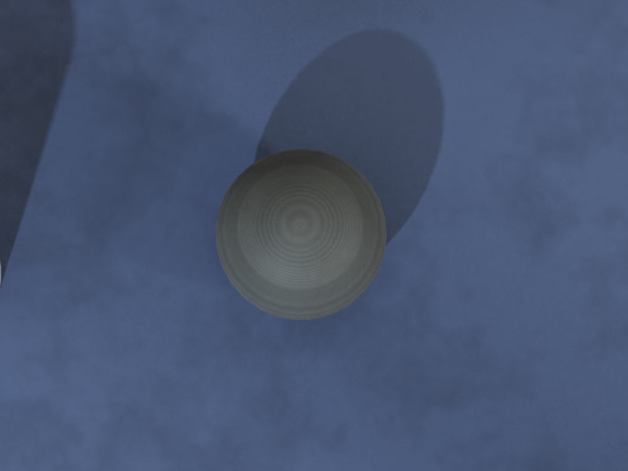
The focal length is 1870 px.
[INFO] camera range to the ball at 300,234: 56.5 centimeters.
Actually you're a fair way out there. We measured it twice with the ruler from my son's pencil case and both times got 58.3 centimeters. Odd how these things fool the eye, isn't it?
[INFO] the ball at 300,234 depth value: 58.3 centimeters.
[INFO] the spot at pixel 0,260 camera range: 63.9 centimeters.
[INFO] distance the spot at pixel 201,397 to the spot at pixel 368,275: 7.7 centimeters.
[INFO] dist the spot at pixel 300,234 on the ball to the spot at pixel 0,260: 11.8 centimeters.
